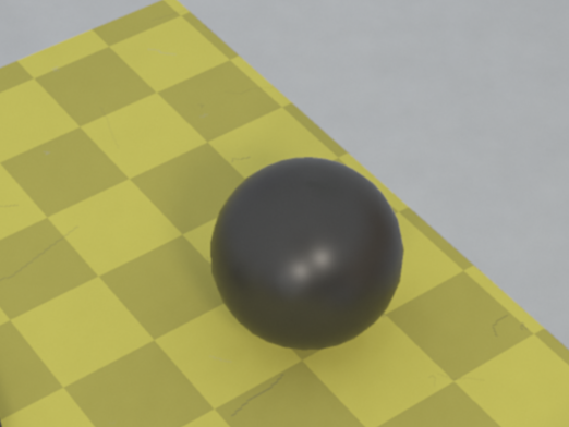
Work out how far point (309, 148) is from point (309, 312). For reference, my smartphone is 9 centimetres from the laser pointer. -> 13 centimetres
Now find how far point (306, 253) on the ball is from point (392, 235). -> 3 centimetres
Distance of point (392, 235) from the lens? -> 51 centimetres
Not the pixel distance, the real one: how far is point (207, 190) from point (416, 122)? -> 122 centimetres
